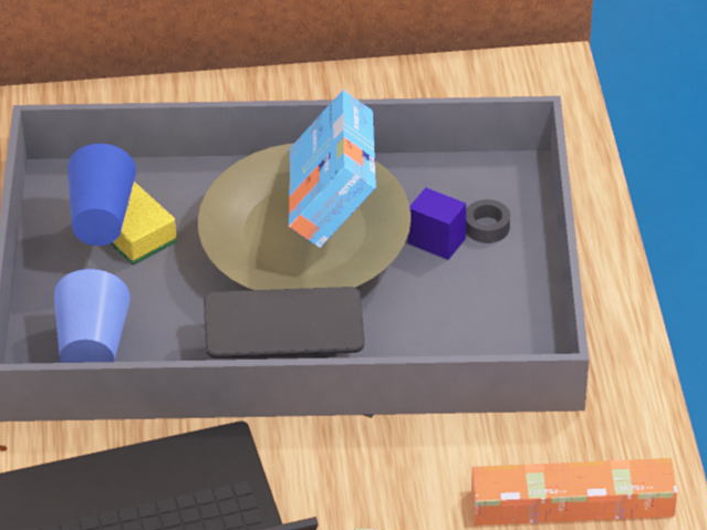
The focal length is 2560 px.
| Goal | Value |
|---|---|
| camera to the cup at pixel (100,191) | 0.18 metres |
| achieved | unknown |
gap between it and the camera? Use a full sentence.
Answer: Along the camera's viewing axis, the cup at pixel (100,191) is 2.66 metres out.
